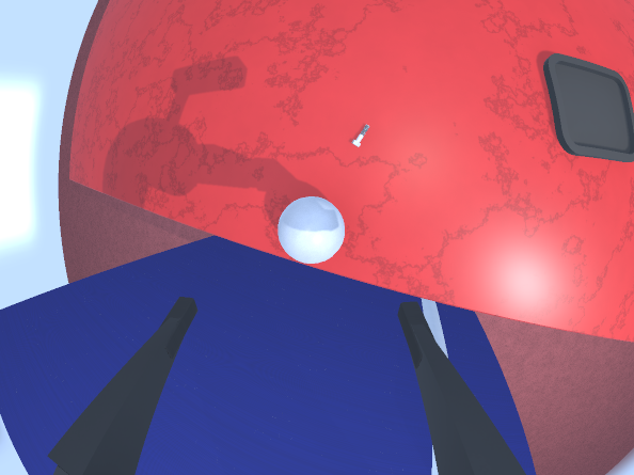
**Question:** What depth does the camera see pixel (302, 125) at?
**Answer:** 21 cm

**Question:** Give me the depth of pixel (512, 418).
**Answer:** 32.4 cm

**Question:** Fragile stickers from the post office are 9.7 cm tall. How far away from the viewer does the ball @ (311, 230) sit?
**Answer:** 17.3 cm

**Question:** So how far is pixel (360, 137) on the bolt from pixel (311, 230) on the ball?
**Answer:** 8.8 cm

